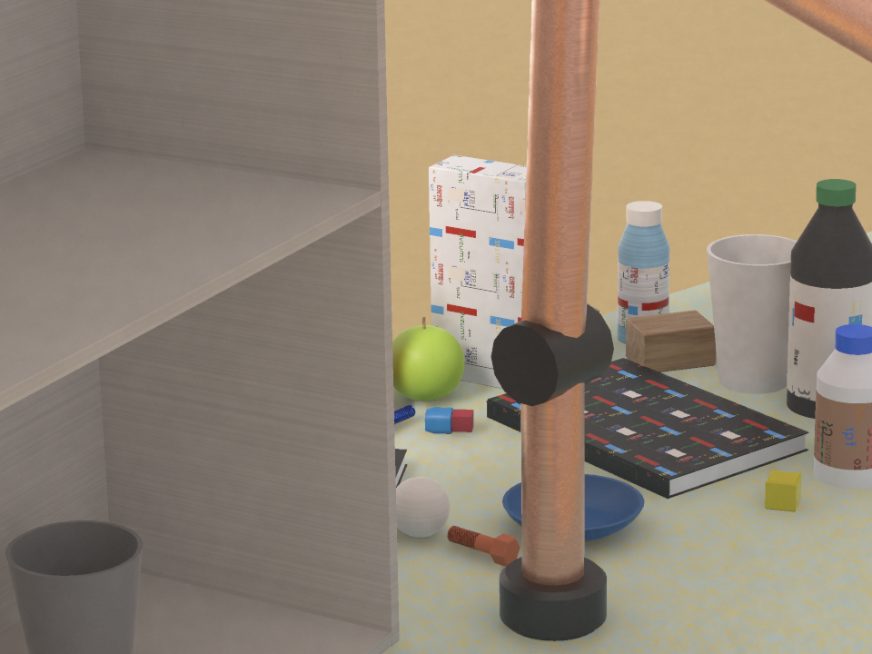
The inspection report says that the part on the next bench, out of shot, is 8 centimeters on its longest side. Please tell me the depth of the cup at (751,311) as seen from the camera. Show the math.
Actual span ≈ 13.0 cm
Opposite edges: (741, 392), (752, 234)
Span in the image = sqrt((752 - 741)^2 + (392 - 234)^2) = 158 px
Focal length ≈ 2700 px
Distance from the camera = focal length * actual span / span in the image = 2700 * 13.0 / 158 = 222.2 cm
